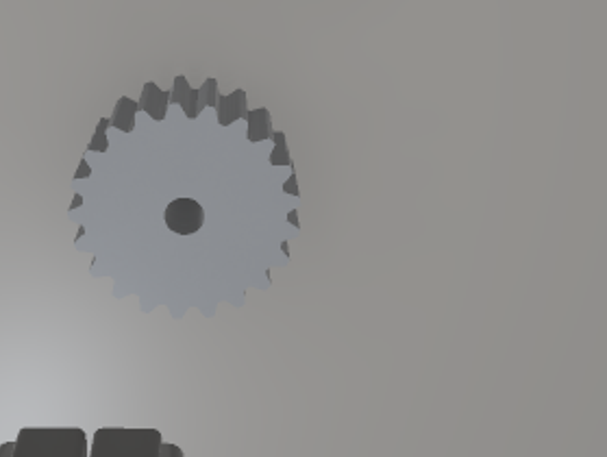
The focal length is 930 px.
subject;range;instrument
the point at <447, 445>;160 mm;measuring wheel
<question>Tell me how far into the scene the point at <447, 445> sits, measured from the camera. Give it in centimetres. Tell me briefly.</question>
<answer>According to the information above, 16 centimetres.</answer>
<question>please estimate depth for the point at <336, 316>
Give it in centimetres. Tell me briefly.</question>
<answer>It's 14.9 centimetres away.</answer>
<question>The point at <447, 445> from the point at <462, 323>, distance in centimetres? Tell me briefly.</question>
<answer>2.3 centimetres</answer>
